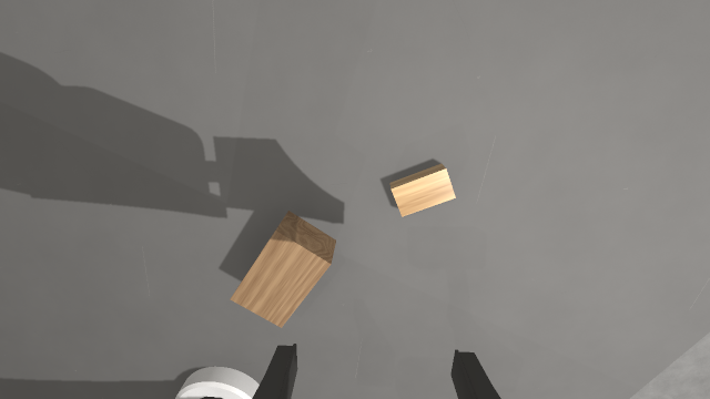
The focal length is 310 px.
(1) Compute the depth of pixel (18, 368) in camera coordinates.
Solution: ~33.2 cm.
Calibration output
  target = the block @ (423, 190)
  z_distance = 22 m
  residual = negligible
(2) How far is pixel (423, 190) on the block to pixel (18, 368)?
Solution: ~46.2 cm.
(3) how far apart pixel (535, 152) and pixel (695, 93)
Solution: ~10.3 cm.
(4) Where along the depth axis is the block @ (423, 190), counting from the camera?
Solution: I think there's been a mix-up: it looks like 22.3 cm, not 22 m.
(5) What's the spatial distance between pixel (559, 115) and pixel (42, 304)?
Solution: ~47.6 cm.
